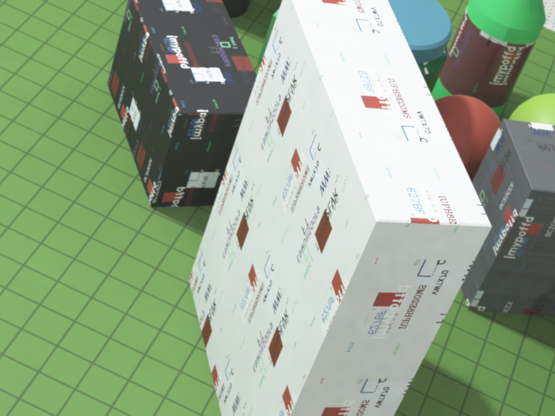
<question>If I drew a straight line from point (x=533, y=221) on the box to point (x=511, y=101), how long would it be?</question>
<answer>259mm</answer>
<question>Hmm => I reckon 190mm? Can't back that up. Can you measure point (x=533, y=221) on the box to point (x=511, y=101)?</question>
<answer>259mm</answer>
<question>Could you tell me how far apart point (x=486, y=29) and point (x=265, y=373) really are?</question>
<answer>395mm</answer>
